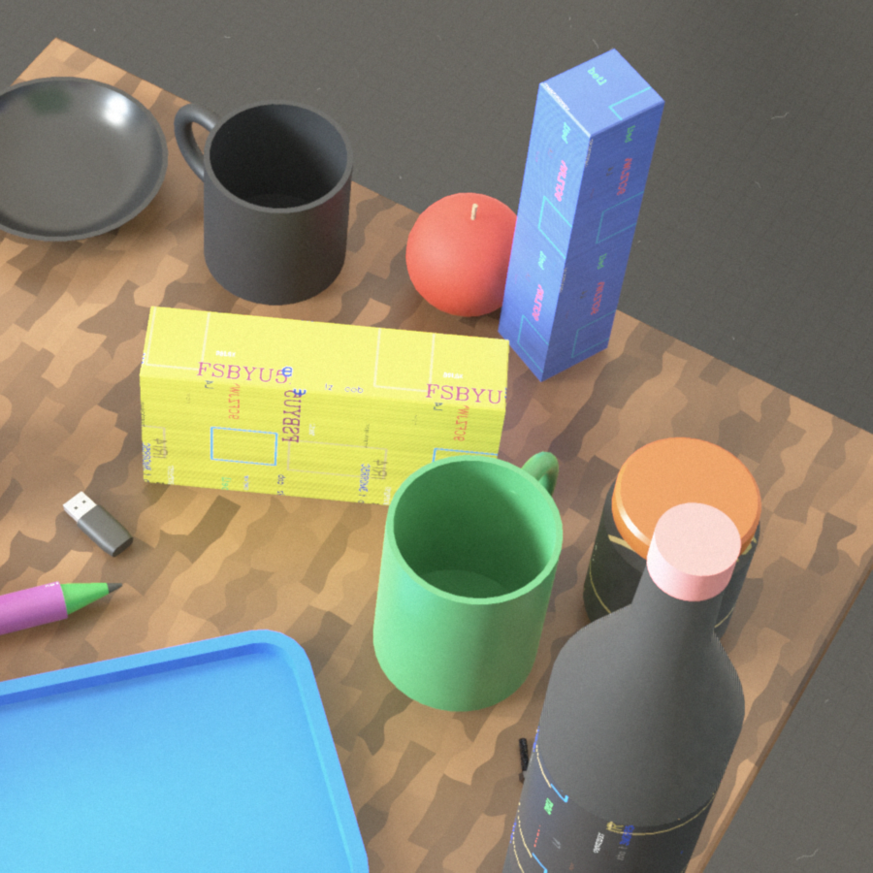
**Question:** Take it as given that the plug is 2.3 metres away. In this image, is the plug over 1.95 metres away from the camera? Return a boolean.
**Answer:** True

